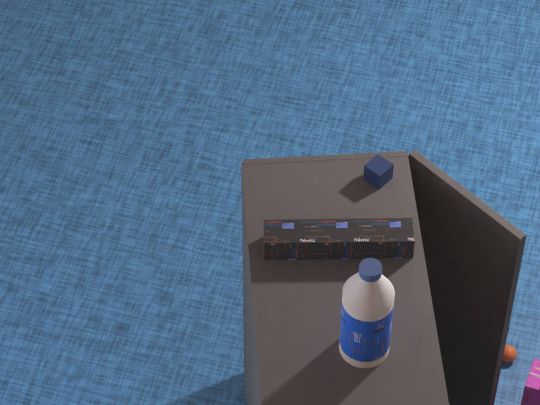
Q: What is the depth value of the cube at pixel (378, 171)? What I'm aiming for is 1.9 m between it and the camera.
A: Around 2.52 m.
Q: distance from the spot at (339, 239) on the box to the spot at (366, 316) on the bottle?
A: Around 0.21 m.
